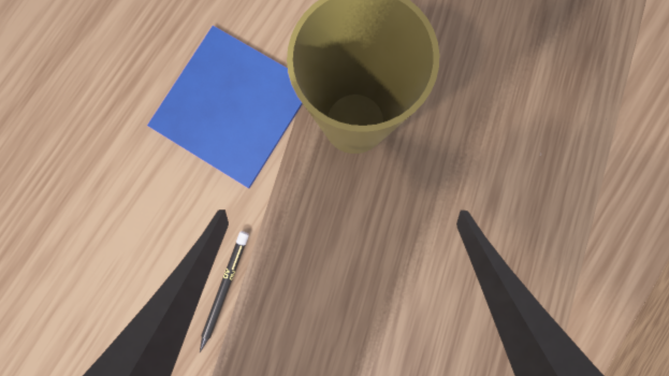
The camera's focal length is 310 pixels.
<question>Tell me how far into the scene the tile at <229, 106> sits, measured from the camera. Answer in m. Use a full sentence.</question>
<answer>Seen from the camera, the tile at <229, 106> lies at a depth of 0.266 m.</answer>
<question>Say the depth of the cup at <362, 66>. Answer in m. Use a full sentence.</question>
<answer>Along the camera's viewing axis, the cup at <362, 66> is 0.222 m out.</answer>
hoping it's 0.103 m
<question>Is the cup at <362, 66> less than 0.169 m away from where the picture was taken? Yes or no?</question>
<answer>no</answer>
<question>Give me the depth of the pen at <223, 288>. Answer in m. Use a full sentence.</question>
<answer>The pen at <223, 288> sits 0.249 m from the camera.</answer>
